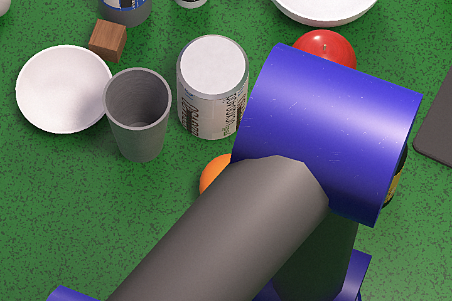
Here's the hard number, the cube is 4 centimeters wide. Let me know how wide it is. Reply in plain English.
Width-wise, the cube comes in at 4 centimeters.

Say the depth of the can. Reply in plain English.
The can sits 160 centimeters from the camera.

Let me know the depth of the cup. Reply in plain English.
The depth of the cup is 168 centimeters.

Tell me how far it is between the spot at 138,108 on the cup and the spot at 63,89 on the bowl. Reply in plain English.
A straight line from the spot at 138,108 on the cup to the spot at 63,89 on the bowl would be 10 centimeters long.

